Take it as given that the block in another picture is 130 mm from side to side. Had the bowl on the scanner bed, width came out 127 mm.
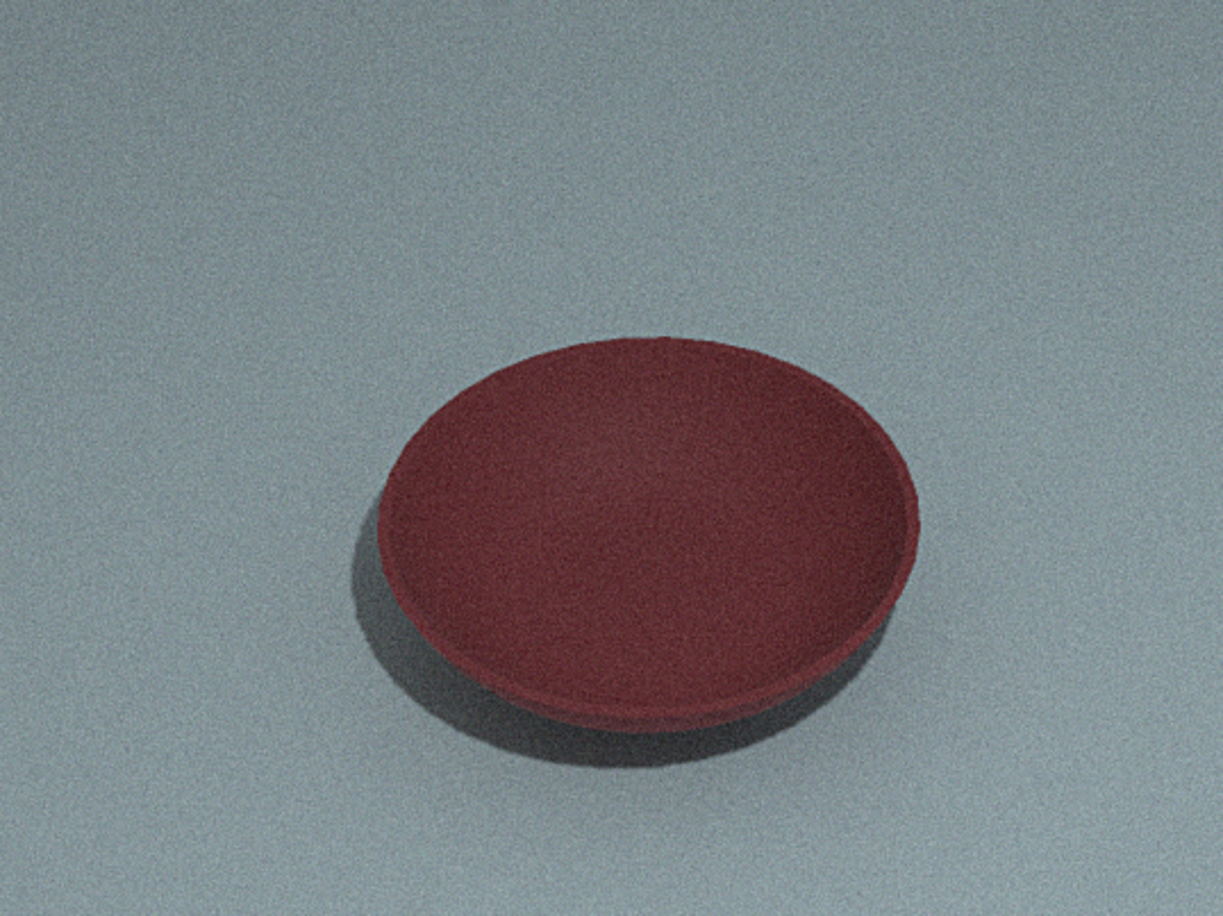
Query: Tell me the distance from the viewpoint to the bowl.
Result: 937 mm
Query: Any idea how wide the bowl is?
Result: 127 mm
